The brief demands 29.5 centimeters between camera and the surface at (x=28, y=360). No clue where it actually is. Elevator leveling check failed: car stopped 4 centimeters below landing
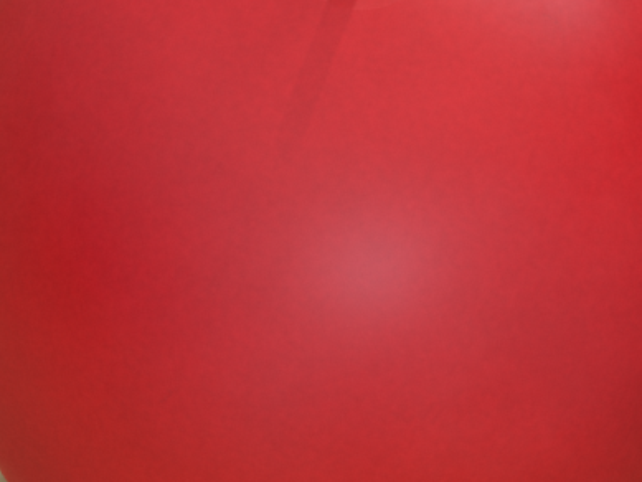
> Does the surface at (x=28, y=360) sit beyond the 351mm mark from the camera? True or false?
True.
